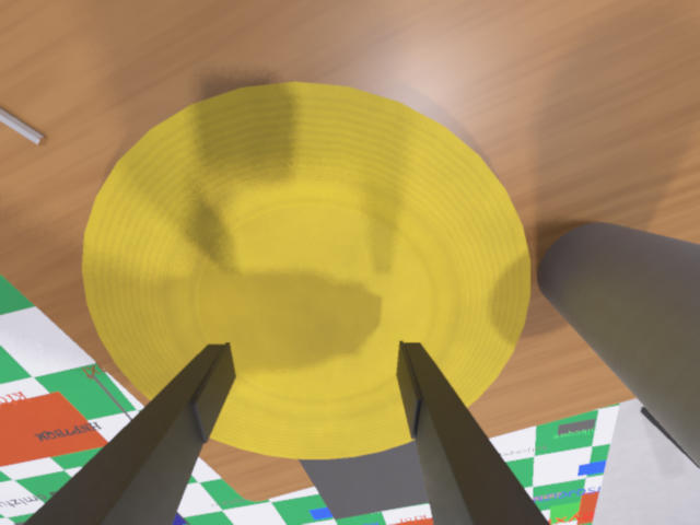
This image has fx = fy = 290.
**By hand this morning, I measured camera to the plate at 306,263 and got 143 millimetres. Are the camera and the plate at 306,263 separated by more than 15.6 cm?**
no

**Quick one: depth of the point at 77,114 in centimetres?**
11.6

